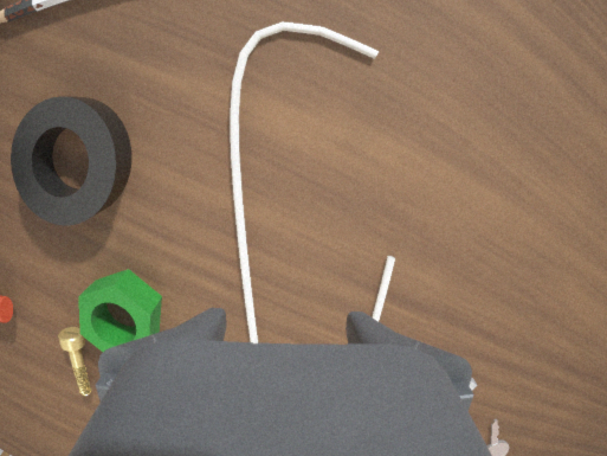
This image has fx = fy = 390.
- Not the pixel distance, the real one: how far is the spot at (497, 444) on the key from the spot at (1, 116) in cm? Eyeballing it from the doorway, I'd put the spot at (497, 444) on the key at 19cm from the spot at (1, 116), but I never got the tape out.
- 38.2cm
